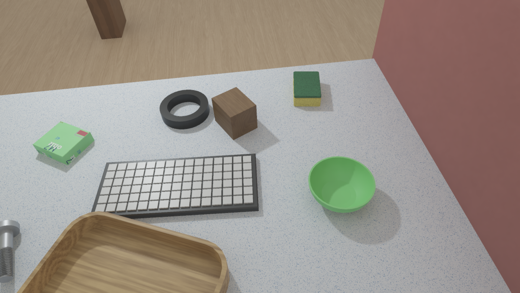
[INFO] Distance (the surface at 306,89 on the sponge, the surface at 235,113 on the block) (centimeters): 19.7
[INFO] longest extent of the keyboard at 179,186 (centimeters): 30
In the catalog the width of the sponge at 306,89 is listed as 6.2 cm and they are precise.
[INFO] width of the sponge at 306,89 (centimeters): 6.2
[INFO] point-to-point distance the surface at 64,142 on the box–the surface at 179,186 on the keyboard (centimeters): 27.8
